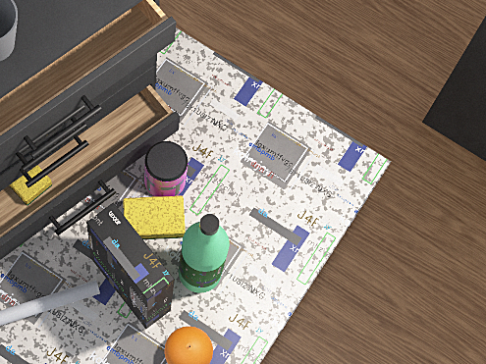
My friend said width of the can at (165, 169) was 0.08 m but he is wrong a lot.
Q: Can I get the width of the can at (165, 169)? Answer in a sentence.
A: Width-wise, the can at (165, 169) comes in at 0.07 m.
